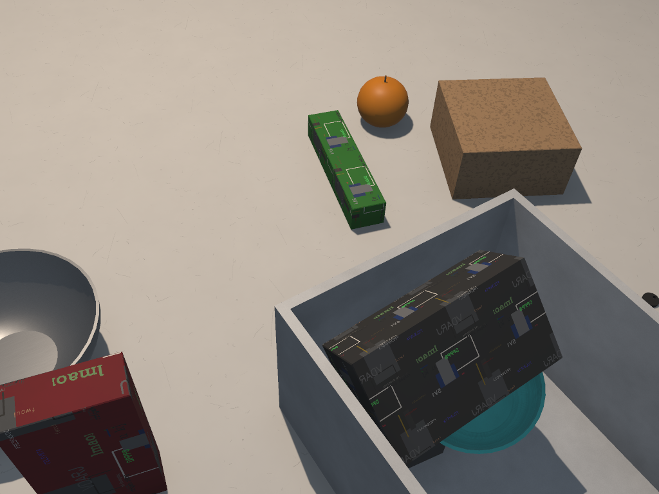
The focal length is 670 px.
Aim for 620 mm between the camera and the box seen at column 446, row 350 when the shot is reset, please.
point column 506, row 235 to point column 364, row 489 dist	281 mm
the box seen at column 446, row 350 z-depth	507 mm
